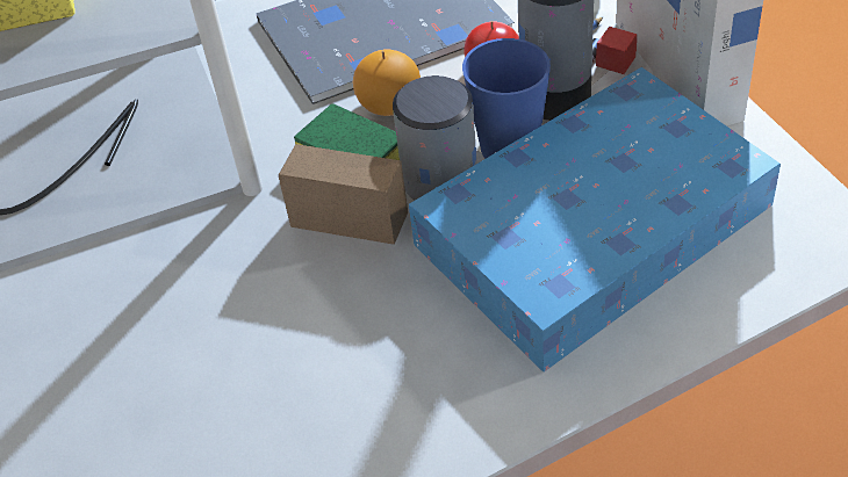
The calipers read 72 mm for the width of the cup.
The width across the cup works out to 72 mm.
